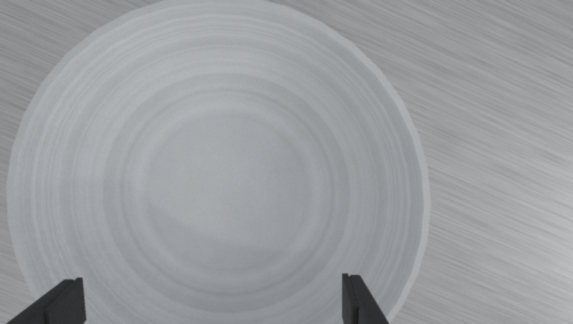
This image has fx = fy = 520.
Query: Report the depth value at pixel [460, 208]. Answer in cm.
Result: approx. 26.6 cm
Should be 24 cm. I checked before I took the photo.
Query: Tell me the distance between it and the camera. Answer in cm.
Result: 24 cm
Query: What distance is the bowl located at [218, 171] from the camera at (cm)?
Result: approx. 23.2 cm
